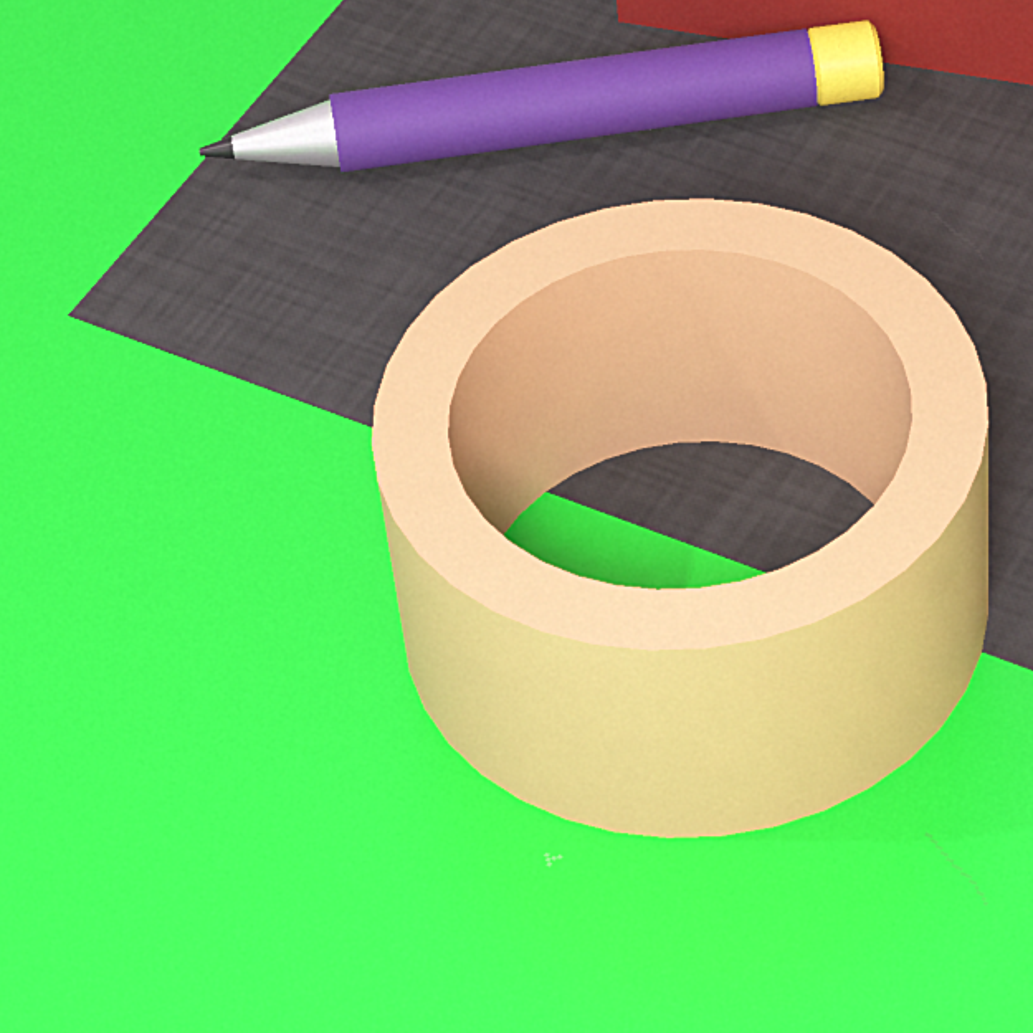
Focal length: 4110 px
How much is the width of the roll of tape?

9.7 cm.

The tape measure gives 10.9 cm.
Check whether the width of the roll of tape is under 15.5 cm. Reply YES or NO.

YES.

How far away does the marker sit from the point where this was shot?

87.6 cm.

